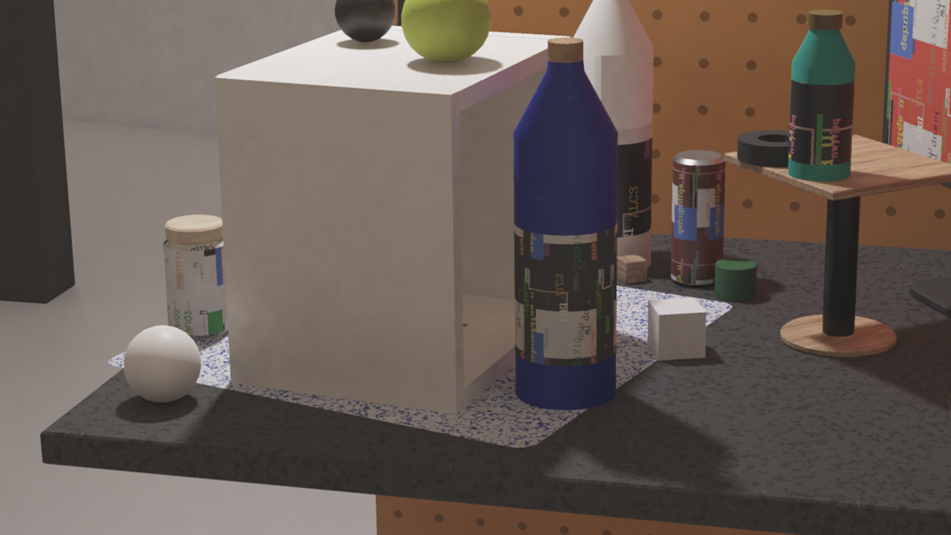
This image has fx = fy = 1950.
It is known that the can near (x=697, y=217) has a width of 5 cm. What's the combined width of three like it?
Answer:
That comes to 15 cm.
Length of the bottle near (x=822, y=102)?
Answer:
The longest visible dimension of the bottle near (x=822, y=102) is 14 cm.
